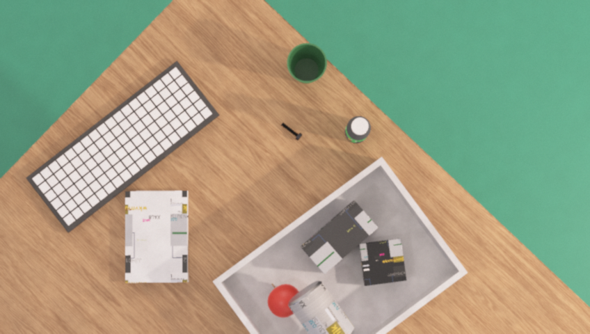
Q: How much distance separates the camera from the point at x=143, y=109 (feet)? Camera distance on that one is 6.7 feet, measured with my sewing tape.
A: 6.7
